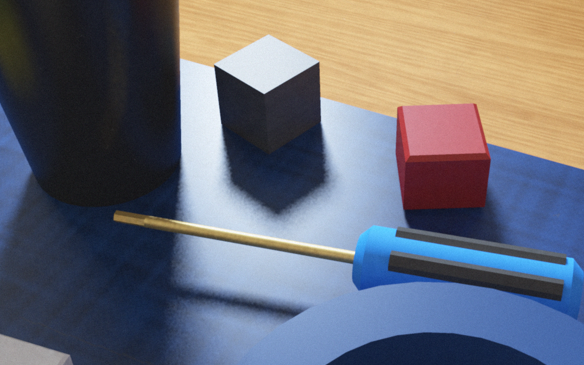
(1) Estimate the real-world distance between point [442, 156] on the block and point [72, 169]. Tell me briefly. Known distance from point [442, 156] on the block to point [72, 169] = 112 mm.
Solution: 112 mm, going by the figure you gave.
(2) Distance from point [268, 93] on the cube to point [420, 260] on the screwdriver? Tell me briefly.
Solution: Straight line: 83 mm.
